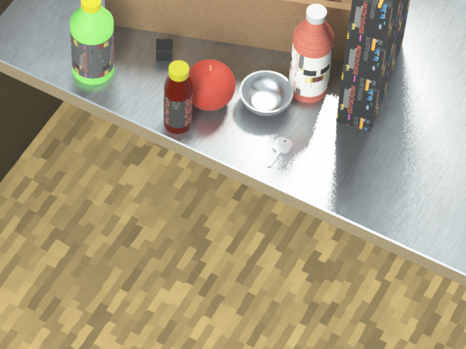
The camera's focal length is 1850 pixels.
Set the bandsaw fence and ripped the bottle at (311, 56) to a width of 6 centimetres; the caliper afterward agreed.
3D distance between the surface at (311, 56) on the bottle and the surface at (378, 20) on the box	17 centimetres
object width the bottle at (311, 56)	6 centimetres
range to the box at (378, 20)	261 centimetres
